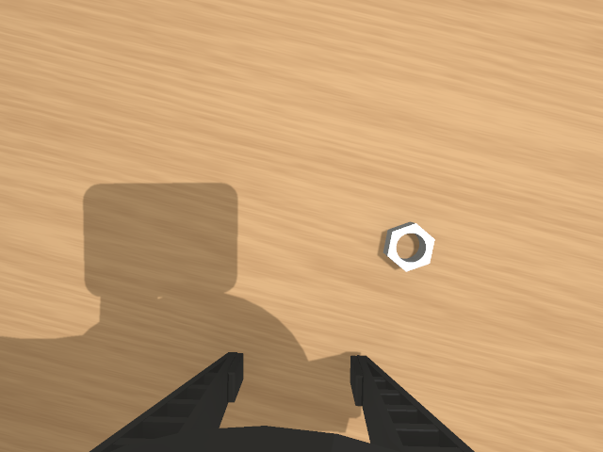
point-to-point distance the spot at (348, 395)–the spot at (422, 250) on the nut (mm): 53
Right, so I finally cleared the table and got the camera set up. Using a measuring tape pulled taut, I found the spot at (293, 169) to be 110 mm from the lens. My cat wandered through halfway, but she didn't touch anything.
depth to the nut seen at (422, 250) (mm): 108
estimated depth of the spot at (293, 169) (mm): 110
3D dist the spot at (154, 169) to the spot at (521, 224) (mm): 110
